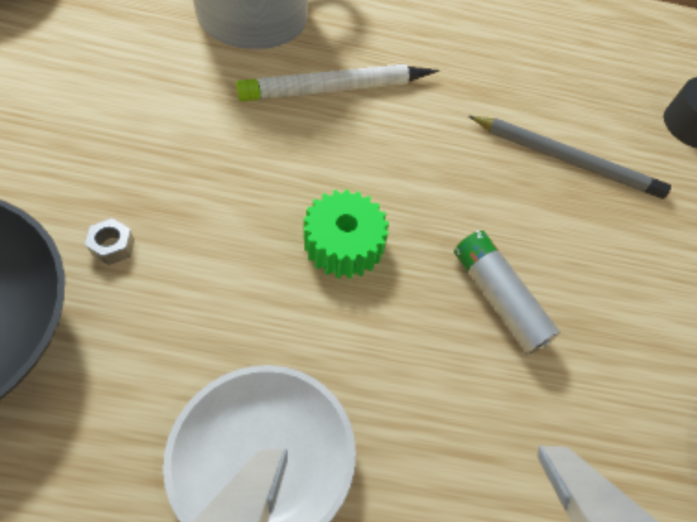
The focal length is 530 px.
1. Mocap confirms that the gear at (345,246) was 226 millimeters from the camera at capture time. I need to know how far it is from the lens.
226 millimeters
